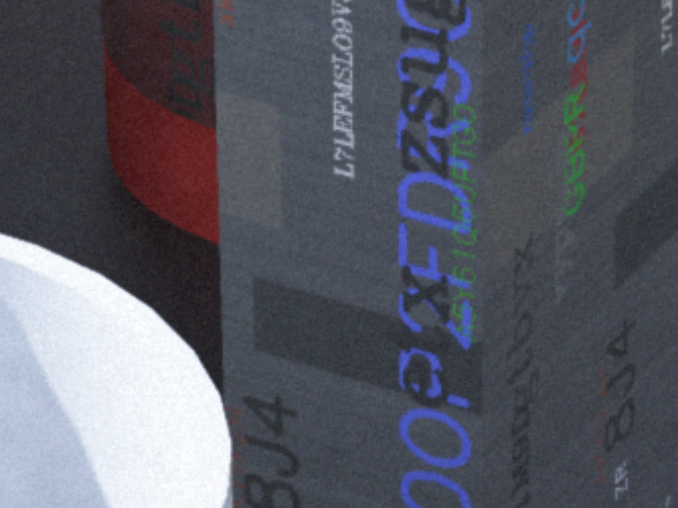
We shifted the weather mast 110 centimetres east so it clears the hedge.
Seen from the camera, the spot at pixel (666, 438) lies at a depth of 56 centimetres.
